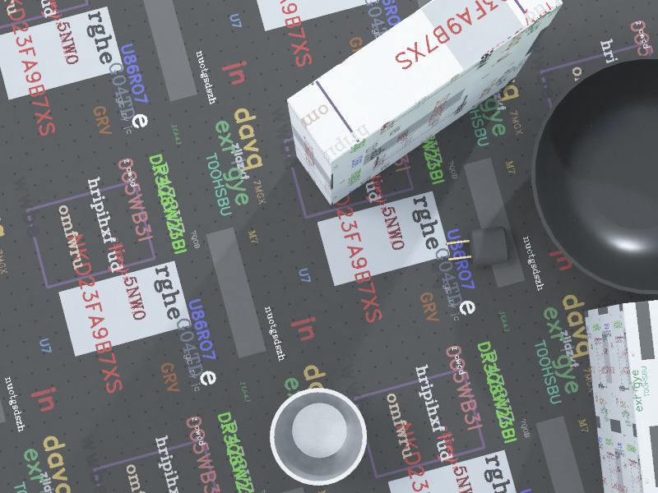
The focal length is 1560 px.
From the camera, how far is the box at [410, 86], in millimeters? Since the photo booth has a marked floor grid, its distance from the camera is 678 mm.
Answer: 678
